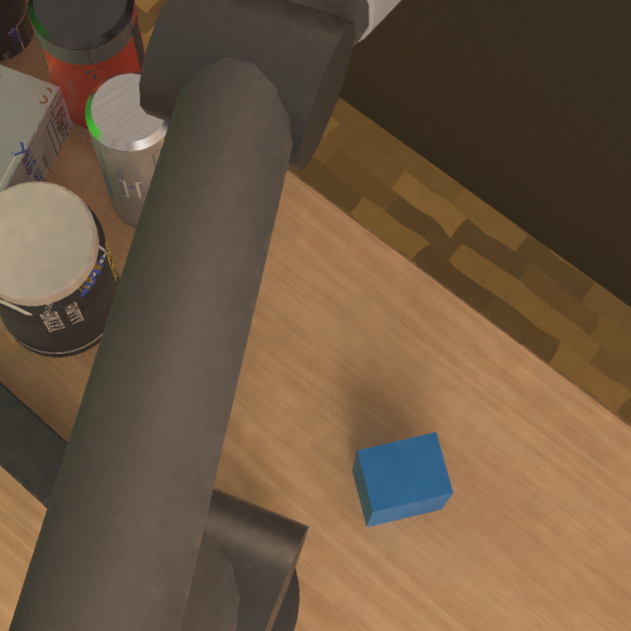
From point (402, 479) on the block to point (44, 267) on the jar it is 9.5in.
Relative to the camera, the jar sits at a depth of 29.1in.
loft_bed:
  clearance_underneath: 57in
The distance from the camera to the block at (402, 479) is 29.7in.
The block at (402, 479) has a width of 2.1in.
